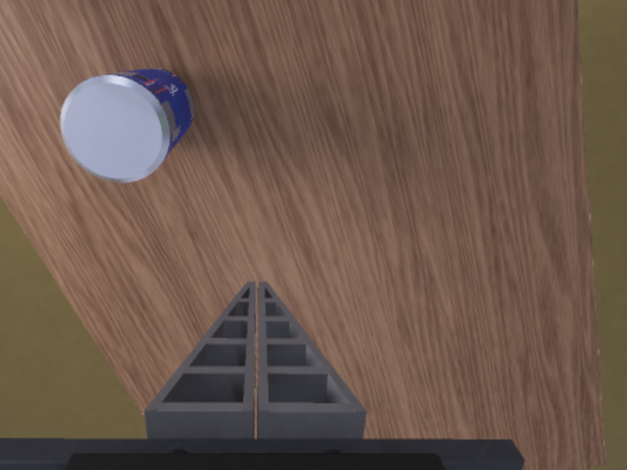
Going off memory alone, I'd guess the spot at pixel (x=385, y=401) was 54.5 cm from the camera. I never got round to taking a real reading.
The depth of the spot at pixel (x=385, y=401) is 52.1 cm.
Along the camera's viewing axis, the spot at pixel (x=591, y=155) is 134.1 cm out.
